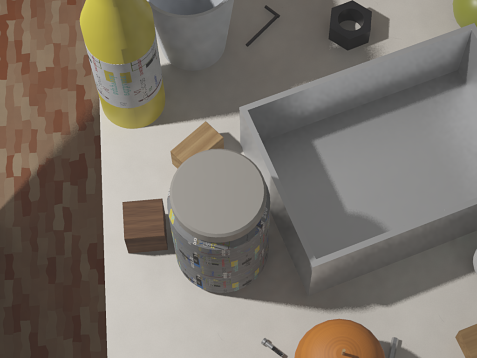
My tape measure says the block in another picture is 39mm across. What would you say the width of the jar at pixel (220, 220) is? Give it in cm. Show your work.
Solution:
Distance from the camera ≈ 82.7 cm
Endpoints: (169, 220), (269, 220)
Apparent size = 269 - 169 = 100 px
Focal length ≈ 1060 px
Physical size = distance from the camera × apparent size / focal length = 82.7 × 100 / 1060 = 7.8 cm
